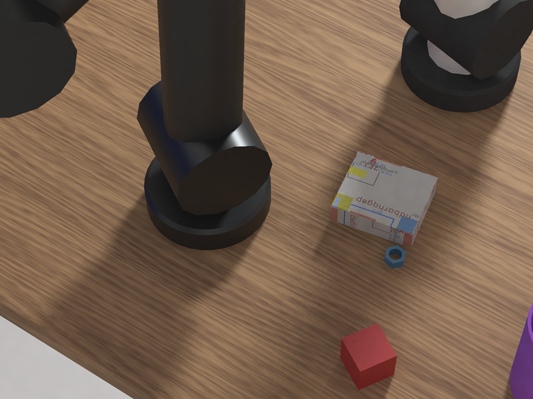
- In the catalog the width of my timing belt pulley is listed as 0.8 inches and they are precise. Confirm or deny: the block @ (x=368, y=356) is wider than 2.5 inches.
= Nope
